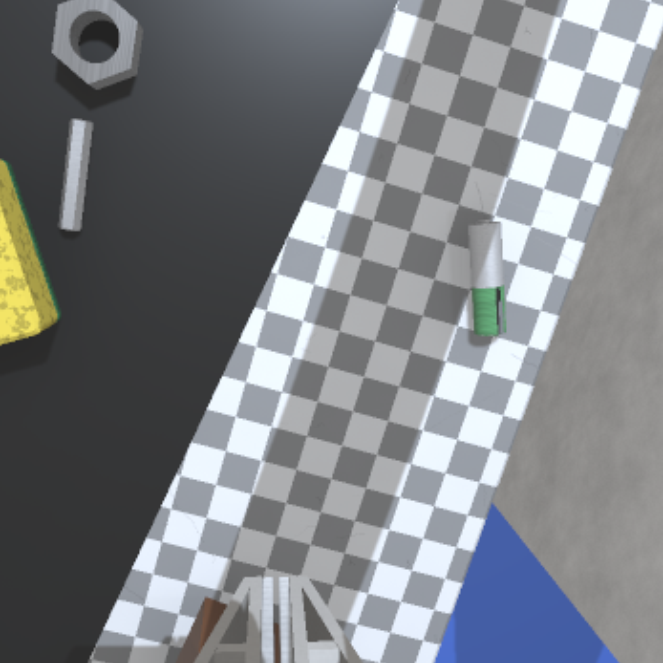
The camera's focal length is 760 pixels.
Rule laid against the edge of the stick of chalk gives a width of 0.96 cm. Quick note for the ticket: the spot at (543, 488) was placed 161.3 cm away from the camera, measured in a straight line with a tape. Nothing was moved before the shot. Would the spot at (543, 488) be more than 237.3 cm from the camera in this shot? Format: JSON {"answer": false}
